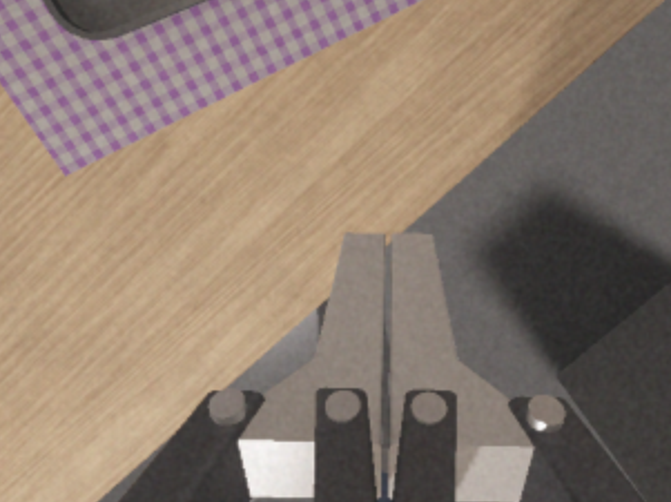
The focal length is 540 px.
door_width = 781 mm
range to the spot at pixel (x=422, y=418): 70 mm
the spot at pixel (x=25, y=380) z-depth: 452 mm
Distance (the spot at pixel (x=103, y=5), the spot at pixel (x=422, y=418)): 364 mm
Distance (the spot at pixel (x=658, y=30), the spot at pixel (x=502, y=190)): 505 mm
